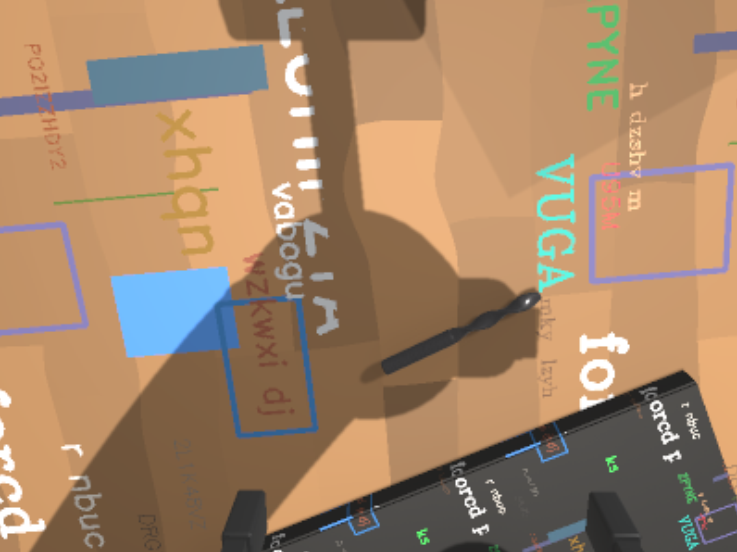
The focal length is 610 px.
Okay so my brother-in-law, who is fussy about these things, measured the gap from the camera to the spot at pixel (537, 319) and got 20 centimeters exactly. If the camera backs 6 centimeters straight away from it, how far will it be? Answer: Going by the figure you gave, it's 26 centimeters.
